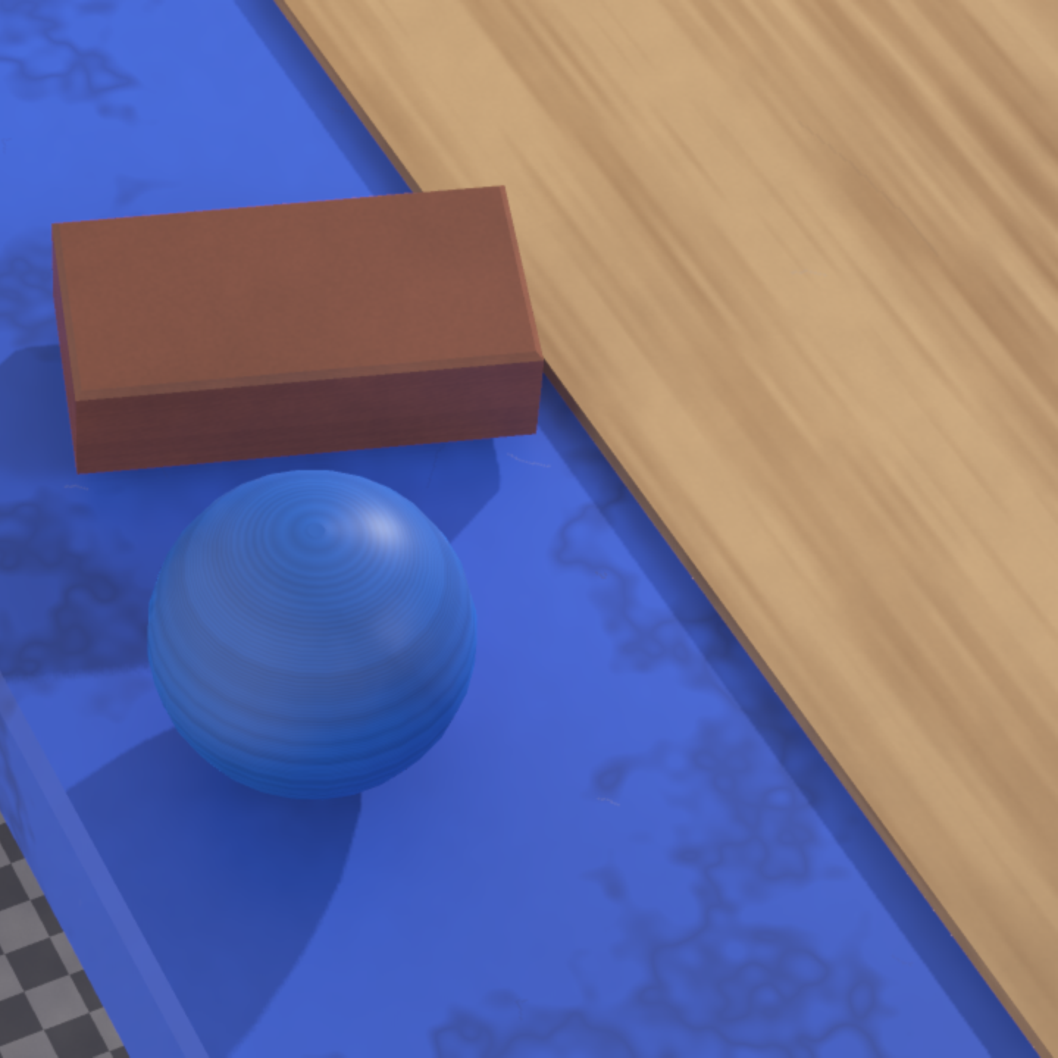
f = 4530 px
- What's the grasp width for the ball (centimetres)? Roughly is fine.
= 4
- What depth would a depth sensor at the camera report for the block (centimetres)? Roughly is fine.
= 58
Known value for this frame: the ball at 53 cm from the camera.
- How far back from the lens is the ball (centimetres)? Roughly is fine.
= 53
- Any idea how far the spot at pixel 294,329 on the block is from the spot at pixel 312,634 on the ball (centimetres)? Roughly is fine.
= 6
